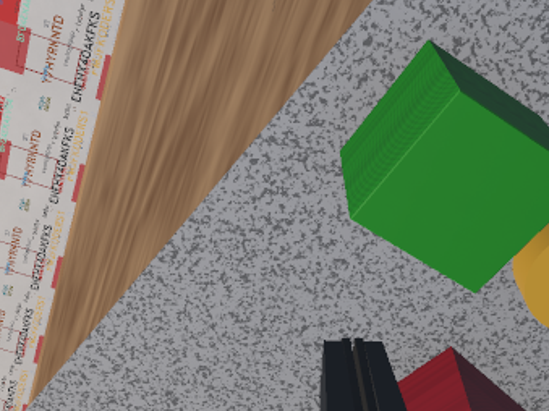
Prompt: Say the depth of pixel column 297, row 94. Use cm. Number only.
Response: 29

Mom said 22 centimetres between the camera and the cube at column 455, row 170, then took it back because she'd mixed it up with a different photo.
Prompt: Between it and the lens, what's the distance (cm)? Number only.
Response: 24.1

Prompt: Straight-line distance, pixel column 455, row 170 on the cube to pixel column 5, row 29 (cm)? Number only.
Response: 102.6

